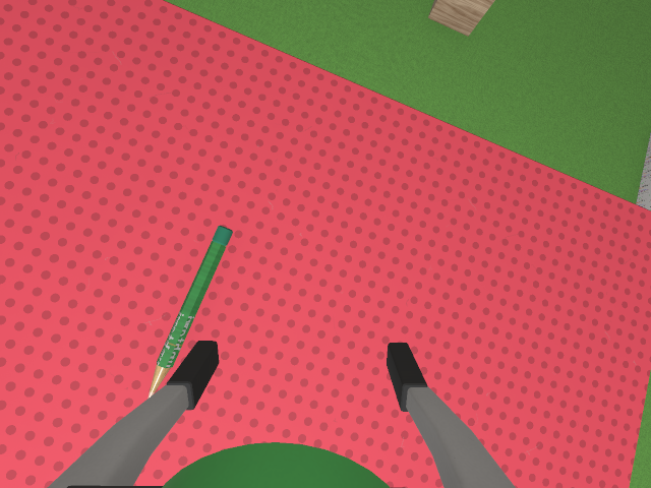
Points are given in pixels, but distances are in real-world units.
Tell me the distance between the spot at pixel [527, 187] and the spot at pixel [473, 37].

Just about 40.9 in.

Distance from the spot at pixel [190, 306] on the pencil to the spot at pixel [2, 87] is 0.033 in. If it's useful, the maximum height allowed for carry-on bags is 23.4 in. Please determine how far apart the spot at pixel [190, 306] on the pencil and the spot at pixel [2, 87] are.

It looks closer to 7.8 in, so I'd double-check that 0.033 in.

